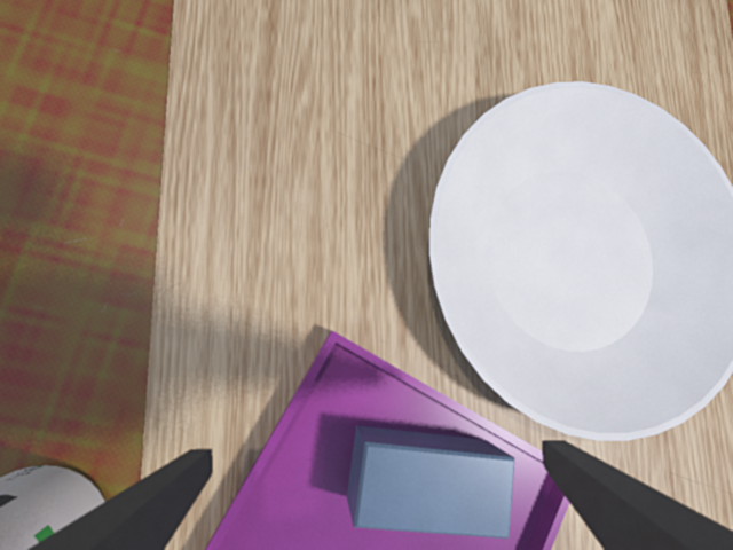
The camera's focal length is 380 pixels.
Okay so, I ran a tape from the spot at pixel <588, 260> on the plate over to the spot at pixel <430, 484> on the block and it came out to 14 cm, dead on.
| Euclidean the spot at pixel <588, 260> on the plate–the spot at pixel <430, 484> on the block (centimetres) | 14 |
